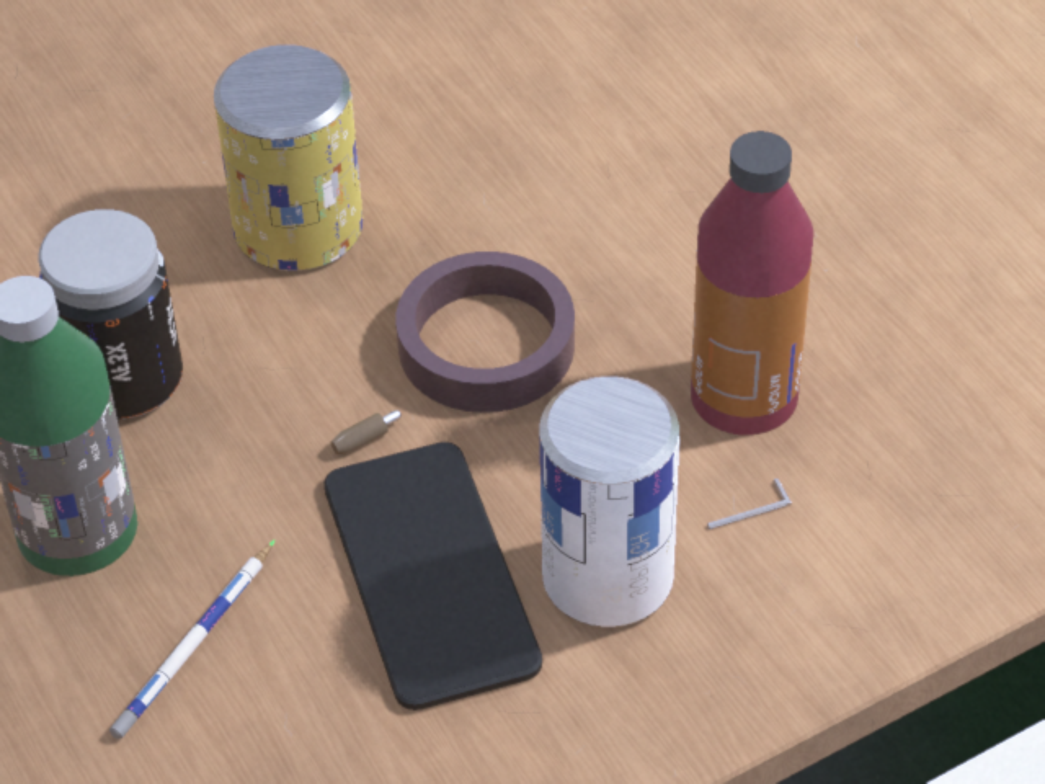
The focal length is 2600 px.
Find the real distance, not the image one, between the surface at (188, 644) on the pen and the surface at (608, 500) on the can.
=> 0.23 m.
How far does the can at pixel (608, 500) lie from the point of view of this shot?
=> 1.22 m.
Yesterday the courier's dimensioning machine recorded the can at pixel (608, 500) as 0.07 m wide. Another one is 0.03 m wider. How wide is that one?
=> 0.1 m.
